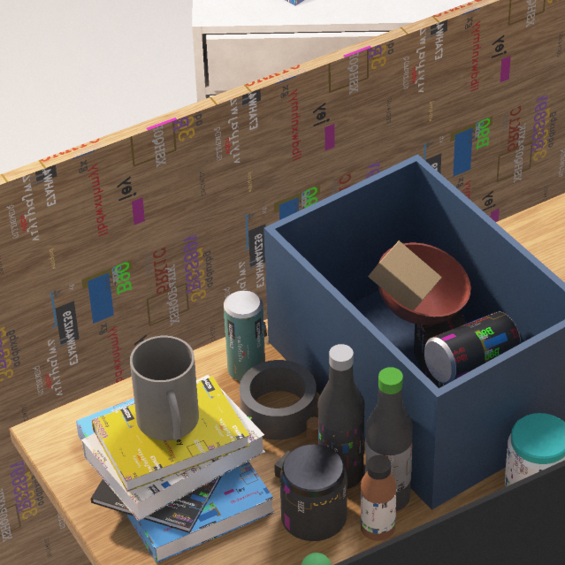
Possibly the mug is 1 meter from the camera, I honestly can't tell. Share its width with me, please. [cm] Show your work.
Depth ~ 249.4 cm
Endpoints: (134, 390), (196, 385)
Span in the image = sqrt((196 - 134)**2 + (390 - 385)**2) = 62 px
Focal length ~ 1970 px
Physical span = depth * span in the image / focal length = 249.4 * 62 / 1970 = 7.8 cm
